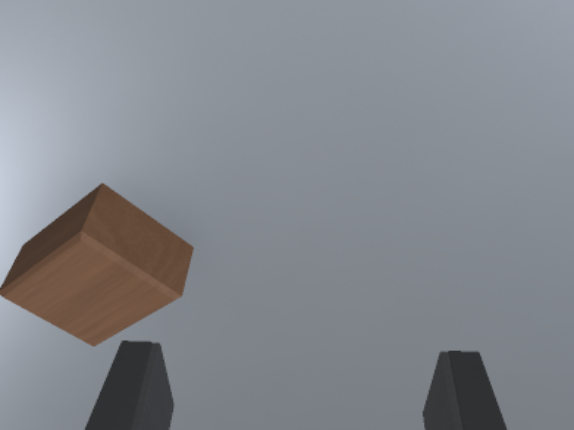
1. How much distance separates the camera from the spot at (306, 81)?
about 4.9 inches
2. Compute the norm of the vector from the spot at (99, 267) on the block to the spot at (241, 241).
about 1.5 inches
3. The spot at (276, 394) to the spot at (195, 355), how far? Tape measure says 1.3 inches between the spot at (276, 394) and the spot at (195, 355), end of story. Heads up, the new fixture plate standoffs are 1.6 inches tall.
1.3 inches
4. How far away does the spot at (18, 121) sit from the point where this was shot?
about 5.2 inches
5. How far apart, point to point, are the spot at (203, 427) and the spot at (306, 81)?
about 6.2 inches
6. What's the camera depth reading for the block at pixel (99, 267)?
about 5.4 inches
